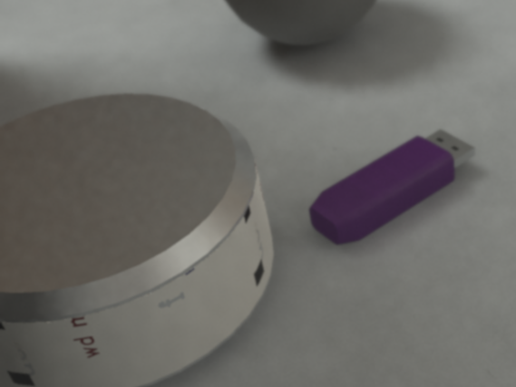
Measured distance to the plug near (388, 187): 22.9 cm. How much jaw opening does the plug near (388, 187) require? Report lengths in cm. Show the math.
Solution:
Distance from the camera ≈ 22.9 cm, as given
Edge pixels: (376, 158), (407, 209)
Size in the image = √((407 − 376)² + (209 − 158)²) = 60 px
Focal length ≈ 900 px
Real size = distance from the camera × size in the image ÷ focal length = 22.9 × 60 ÷ 900 = 1.5 cm
